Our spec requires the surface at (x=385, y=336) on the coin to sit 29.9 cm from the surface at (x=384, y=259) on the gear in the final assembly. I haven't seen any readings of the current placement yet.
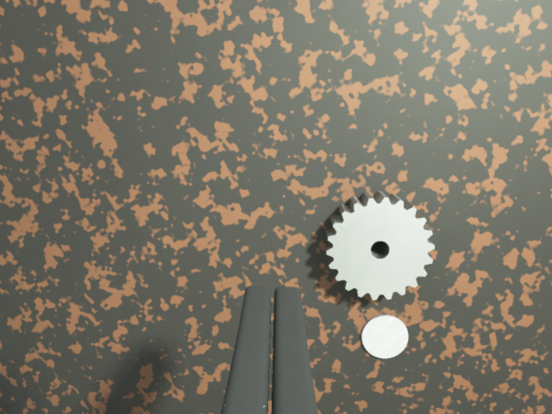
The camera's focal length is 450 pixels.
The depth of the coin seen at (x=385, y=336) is 22.4 cm.
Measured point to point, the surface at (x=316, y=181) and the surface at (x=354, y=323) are 7.4 cm apart.
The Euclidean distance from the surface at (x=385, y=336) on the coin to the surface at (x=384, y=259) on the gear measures 4.8 cm.
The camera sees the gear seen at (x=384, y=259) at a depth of 20.1 cm.
